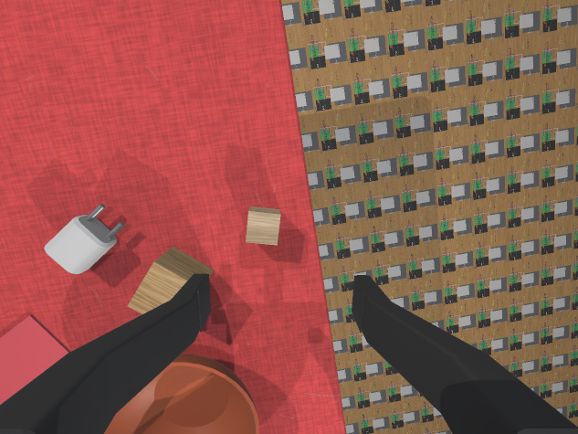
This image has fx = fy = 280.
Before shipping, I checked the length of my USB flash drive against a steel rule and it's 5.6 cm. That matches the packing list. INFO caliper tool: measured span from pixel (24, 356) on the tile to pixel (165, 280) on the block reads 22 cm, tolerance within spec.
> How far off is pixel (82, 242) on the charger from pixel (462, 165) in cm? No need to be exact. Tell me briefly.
Straight line: 183 cm.
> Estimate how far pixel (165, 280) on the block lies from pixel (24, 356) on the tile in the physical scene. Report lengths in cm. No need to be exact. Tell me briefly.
That's given as 22 cm.
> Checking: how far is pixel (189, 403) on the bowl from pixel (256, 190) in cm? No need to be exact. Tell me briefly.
I get 27 cm.
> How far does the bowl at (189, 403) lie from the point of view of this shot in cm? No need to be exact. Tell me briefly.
34 cm from the camera.
